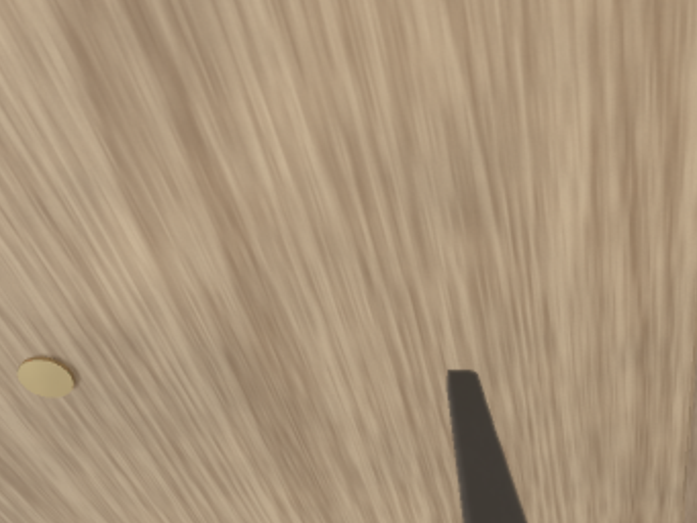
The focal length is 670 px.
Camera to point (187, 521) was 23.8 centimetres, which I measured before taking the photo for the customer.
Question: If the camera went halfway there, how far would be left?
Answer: 11.9 centimetres

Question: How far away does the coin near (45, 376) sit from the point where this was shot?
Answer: 19.1 centimetres

